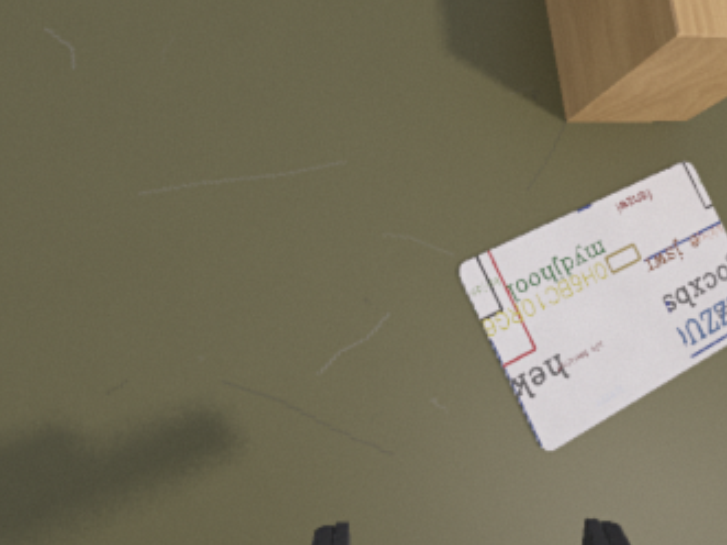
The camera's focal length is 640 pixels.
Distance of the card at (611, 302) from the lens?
The z-distance from the camera to the card at (611, 302) is 17.7 centimetres.
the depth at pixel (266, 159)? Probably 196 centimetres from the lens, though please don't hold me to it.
Pixel (266, 159) sits 16.3 centimetres from the camera.
